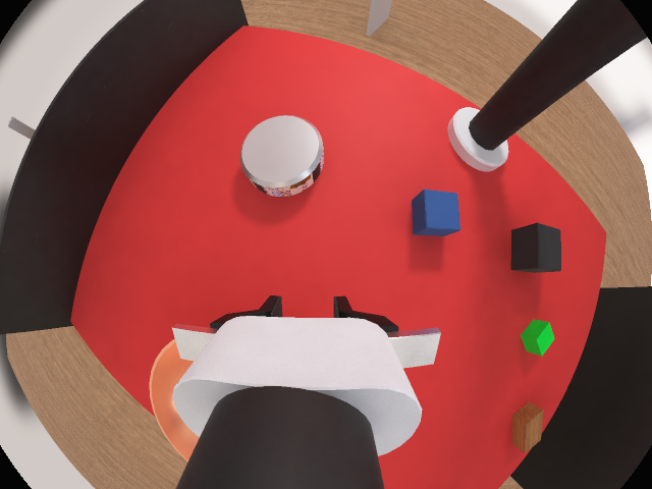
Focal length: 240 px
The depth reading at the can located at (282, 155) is 21 cm.
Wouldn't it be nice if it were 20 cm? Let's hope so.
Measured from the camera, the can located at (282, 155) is 21 cm away.
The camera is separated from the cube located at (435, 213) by 20 cm.
